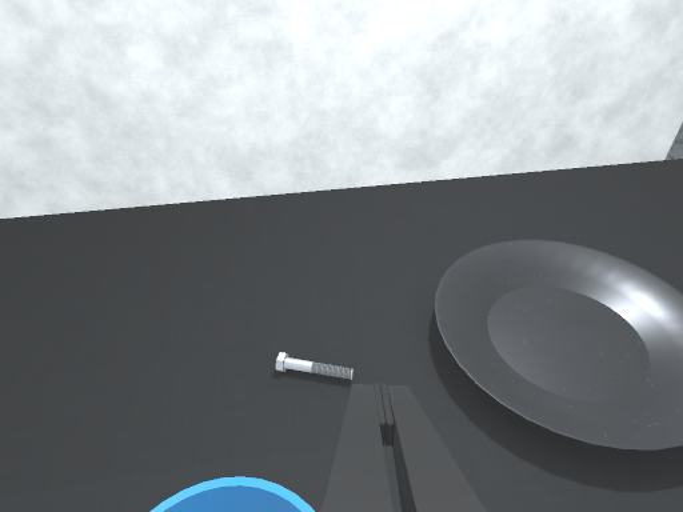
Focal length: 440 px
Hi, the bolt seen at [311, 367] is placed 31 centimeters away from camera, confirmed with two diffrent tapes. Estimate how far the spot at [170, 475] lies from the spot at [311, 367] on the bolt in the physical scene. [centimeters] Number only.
10.8
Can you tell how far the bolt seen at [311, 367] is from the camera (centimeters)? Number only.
31
